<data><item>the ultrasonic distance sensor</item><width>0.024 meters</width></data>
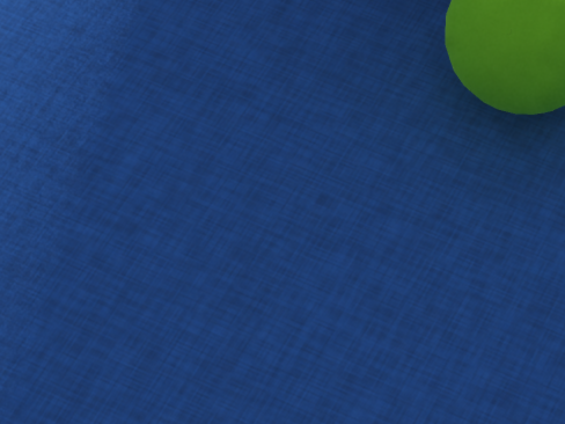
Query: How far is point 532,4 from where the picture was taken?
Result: 0.763 meters
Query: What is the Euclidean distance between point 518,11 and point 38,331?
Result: 0.221 meters
